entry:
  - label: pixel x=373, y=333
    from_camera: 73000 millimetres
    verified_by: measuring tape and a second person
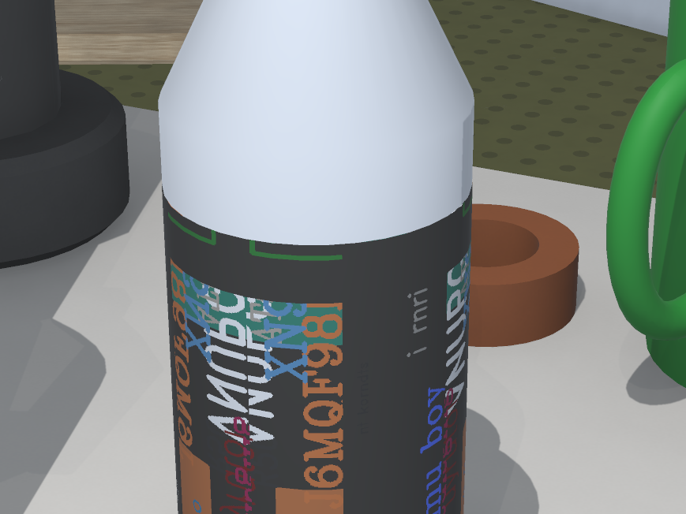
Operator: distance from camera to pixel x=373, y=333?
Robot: It looks closer to 335 millimetres, so I'd double-check that 73000 millimetres.
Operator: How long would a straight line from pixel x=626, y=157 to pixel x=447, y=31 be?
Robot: 2725 millimetres
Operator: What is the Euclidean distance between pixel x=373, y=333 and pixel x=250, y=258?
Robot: 27 millimetres
